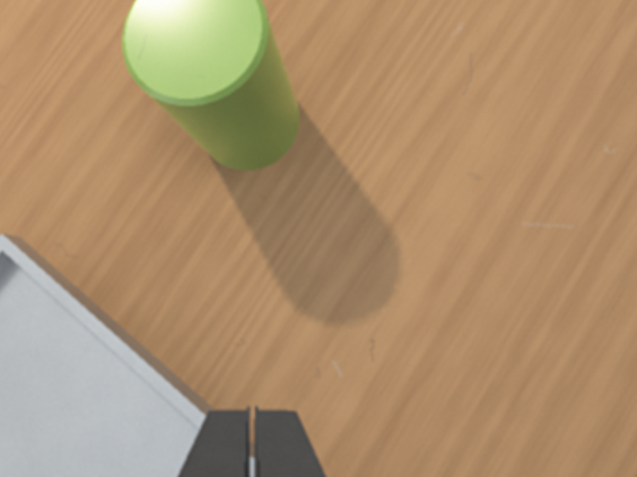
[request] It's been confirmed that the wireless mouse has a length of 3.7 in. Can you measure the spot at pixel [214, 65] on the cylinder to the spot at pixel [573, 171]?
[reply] 4.4 in
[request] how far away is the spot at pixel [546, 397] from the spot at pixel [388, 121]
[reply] 3.5 in
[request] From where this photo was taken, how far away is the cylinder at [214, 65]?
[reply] 4.9 in
